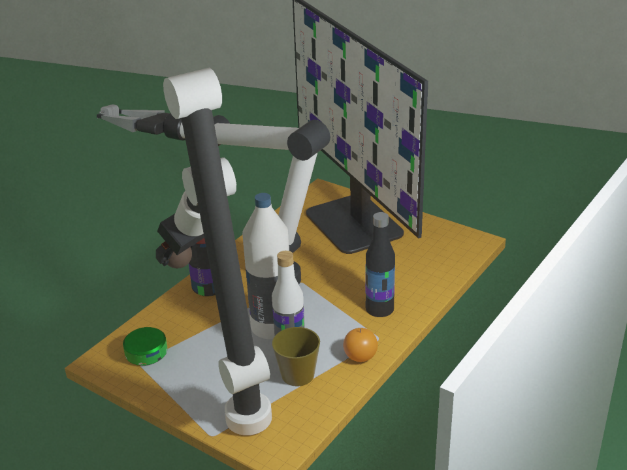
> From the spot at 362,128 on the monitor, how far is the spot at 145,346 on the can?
approx 67 cm
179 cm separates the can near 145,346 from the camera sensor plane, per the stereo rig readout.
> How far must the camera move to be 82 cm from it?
It works out to 97 cm.
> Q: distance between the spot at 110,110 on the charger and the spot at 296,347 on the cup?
I get 74 cm.
